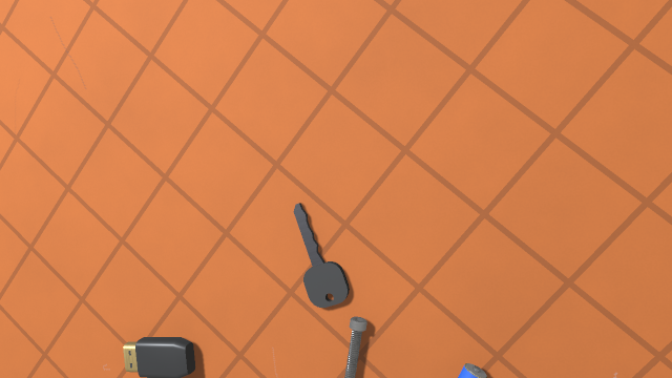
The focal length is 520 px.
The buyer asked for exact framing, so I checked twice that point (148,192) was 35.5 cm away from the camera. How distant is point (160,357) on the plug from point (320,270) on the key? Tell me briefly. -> It comes to 12.8 cm.
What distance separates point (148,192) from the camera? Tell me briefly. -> The depth is 35.5 cm.
